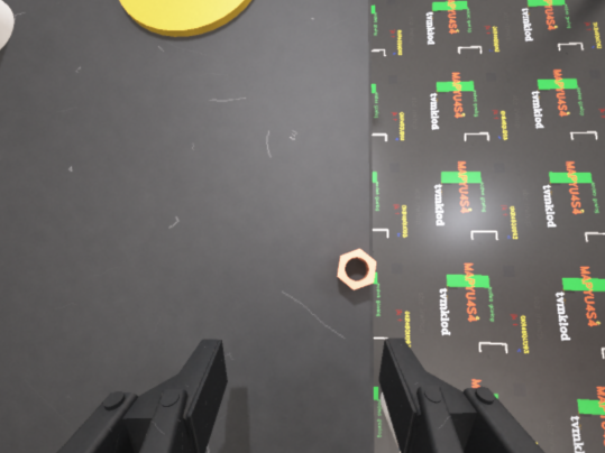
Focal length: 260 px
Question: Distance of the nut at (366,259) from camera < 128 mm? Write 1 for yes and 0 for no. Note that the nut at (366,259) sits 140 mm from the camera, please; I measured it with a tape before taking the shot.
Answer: 0.

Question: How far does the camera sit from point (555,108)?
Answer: 960 mm.

